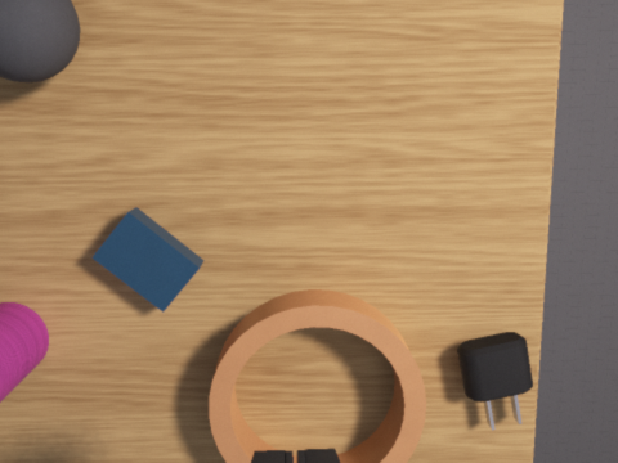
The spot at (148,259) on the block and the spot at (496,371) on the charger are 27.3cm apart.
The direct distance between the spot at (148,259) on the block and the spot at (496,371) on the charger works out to 27.3cm.
